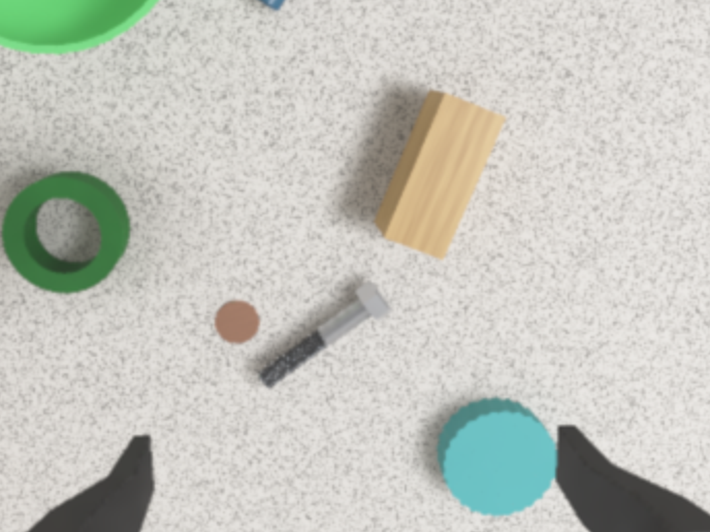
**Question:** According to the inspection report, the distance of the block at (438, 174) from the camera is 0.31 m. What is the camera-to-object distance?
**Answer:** That's 0.31 m.

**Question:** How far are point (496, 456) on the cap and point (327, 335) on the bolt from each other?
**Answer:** 0.1 m

